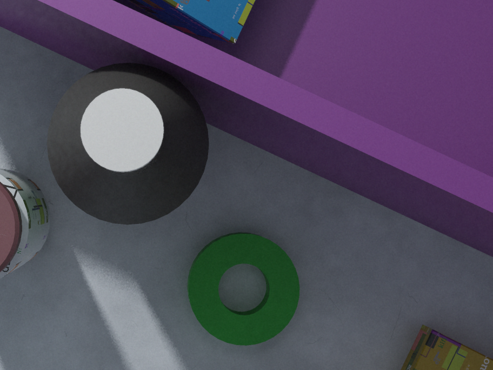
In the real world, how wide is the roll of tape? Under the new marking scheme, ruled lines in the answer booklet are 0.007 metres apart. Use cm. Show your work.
Depth ≈ 65.8 cm
Edge pixels: (194, 313), (292, 264)
Span in pixels = √((292 - 194)² + (313 - 264)²) = 110 px
Focal length ≈ 1060 px
Actual span = depth × span in pixels / focal length = 65.8 × 110 / 1060 = 6.8 cm
